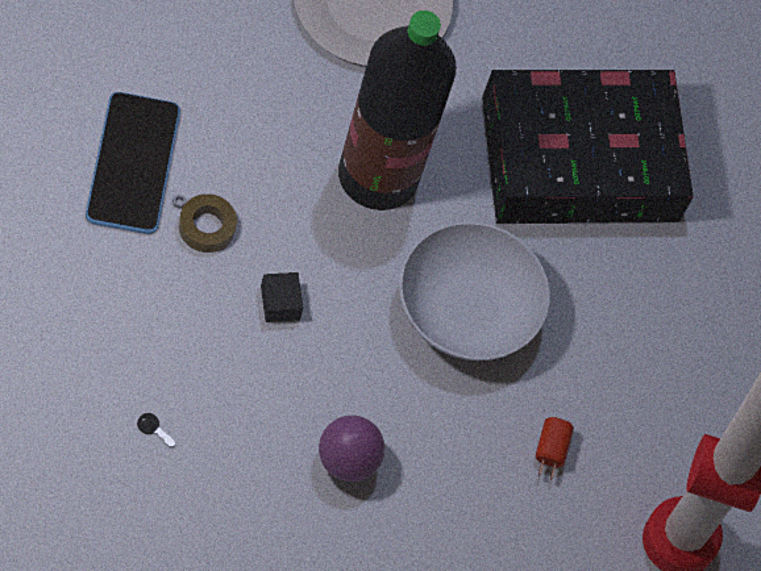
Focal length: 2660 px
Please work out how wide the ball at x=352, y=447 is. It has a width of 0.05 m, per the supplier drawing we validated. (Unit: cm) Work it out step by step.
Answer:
Real size ≈ 5.0 cm (from the question)
So the width is 5.0 cm.
